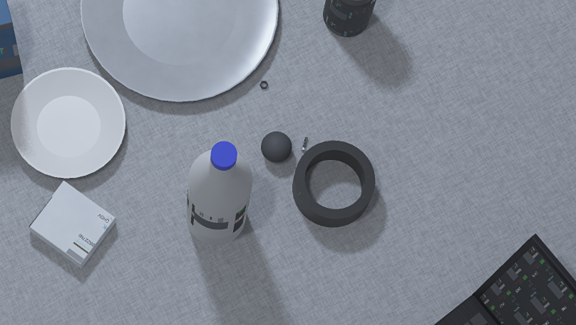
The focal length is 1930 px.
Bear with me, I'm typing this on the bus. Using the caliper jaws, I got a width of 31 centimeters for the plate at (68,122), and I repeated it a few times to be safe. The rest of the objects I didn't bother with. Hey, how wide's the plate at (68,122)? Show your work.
Real span = 31.0 cm (given)
No estimate is needed, so the answer is 31.0 cm.
